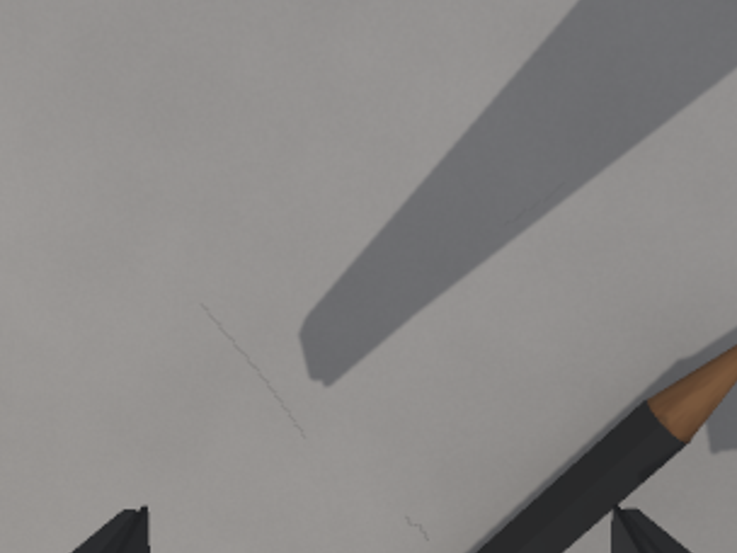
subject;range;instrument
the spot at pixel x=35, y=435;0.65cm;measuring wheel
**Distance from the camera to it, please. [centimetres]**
It looks closer to 16.4cm, so I'd double-check that 0.65cm.

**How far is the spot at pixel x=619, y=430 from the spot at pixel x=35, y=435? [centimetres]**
10cm

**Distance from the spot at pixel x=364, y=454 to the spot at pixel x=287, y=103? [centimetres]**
6cm

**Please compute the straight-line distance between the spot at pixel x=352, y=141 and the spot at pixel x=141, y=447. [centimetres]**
6.7cm

